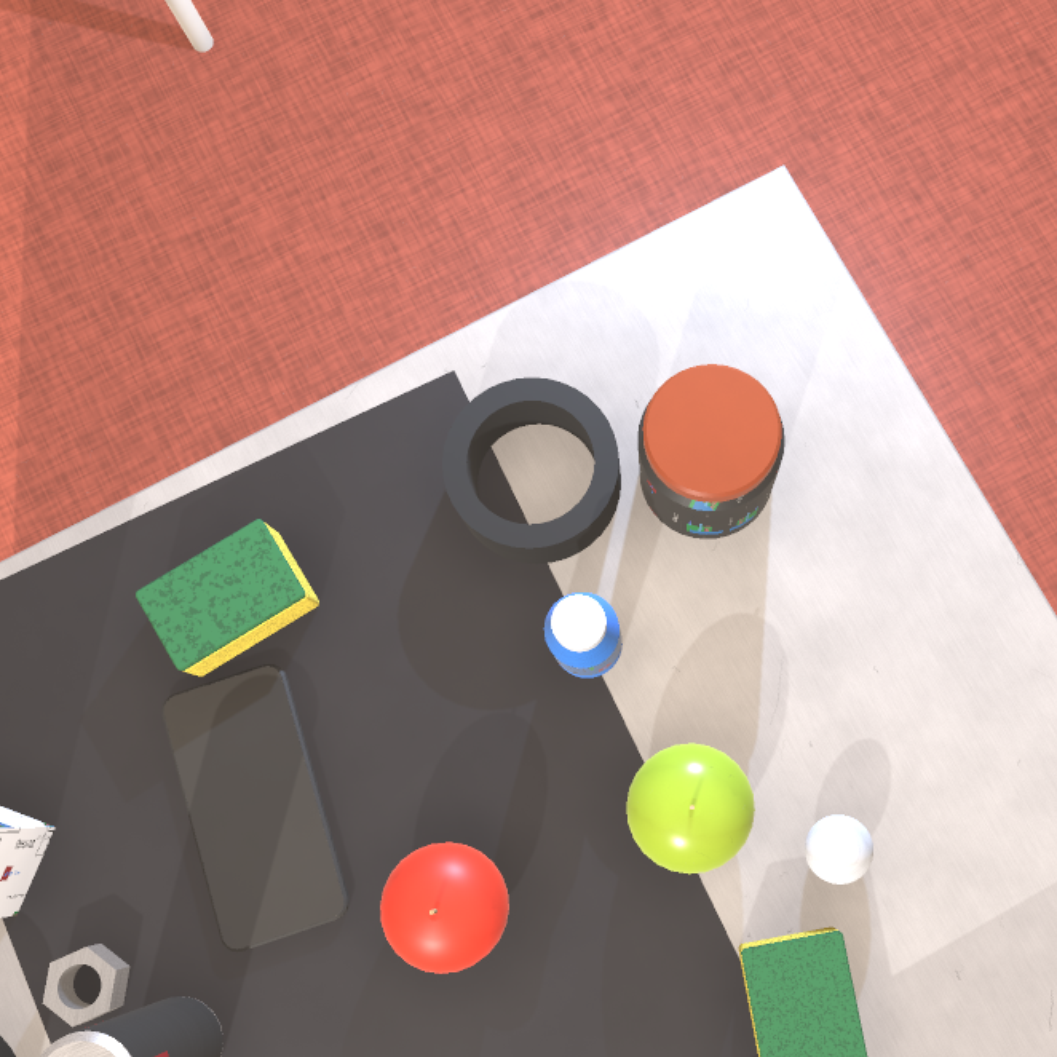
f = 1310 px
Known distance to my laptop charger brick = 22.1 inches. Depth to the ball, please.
29.2 inches
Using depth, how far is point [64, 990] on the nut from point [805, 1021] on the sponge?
16.8 inches
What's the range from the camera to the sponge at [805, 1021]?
28.8 inches
